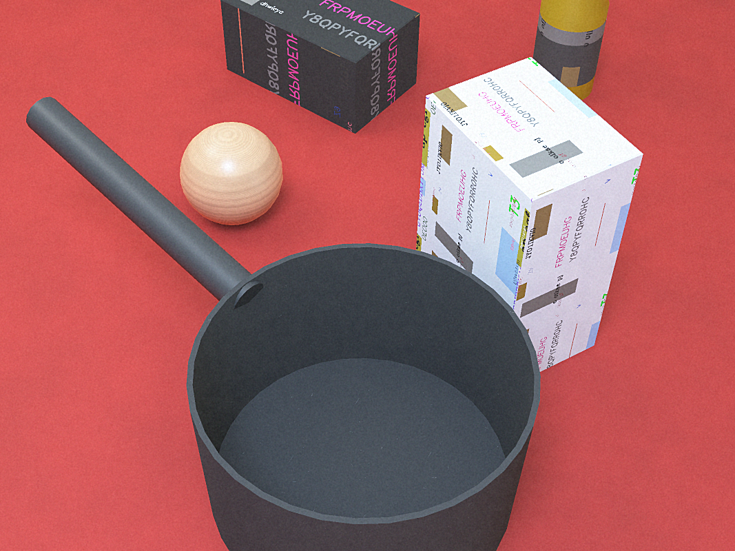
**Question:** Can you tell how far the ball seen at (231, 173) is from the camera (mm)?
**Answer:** 690mm

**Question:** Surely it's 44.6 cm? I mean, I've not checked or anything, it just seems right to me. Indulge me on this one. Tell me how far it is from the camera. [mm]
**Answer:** 690mm

